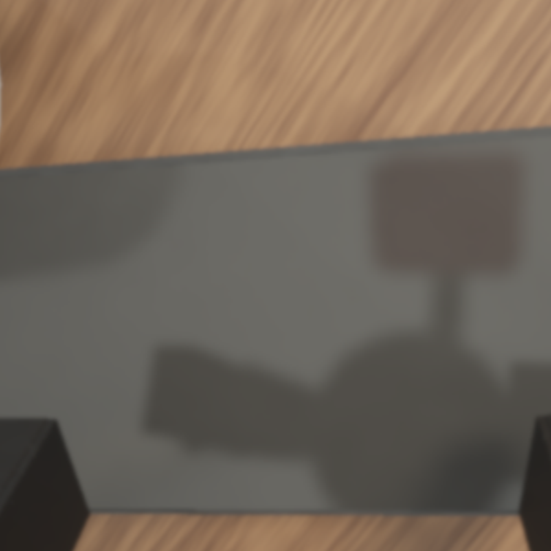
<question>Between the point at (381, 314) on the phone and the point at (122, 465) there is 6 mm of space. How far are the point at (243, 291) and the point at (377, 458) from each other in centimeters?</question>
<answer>3.9 cm.</answer>
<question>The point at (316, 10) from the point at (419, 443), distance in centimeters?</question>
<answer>8 cm.</answer>
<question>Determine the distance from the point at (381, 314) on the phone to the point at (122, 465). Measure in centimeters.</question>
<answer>About 6 cm, going by the photo. Is 6 mm a typo?</answer>
